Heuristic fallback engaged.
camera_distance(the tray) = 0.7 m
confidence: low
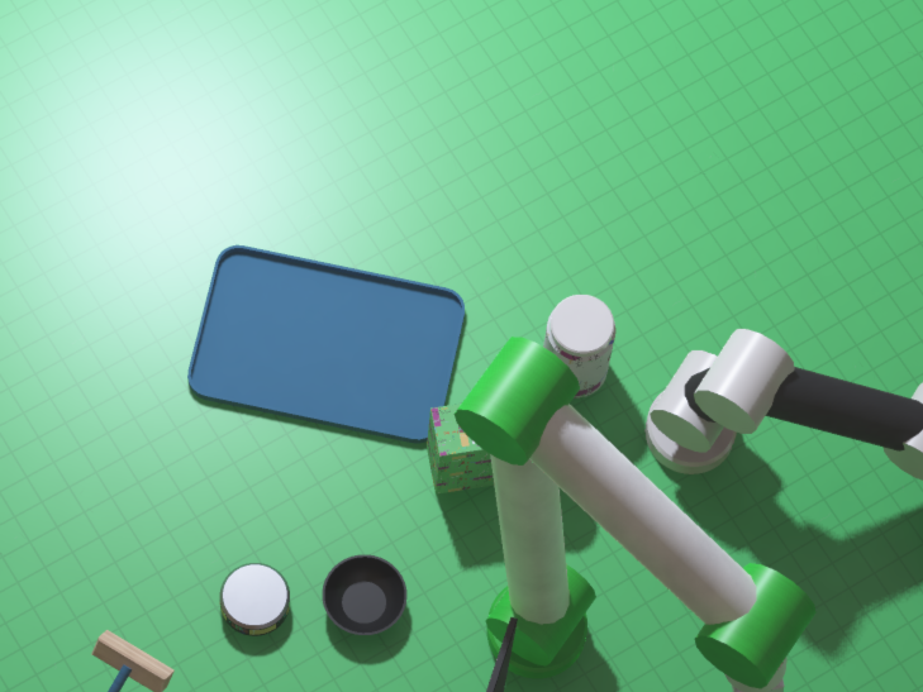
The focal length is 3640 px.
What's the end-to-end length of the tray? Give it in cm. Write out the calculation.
Distance from the camera ≈ 456.2 cm
Edge pixels: (201, 317), (450, 369)
Span in the image = sqrt((450 - 201)^2 + (369 - 317)^2) = 254 px
Physical span = distance from the camera * span in the image / focal length = 456.2 * 254 / 3640 = 31.8 cm
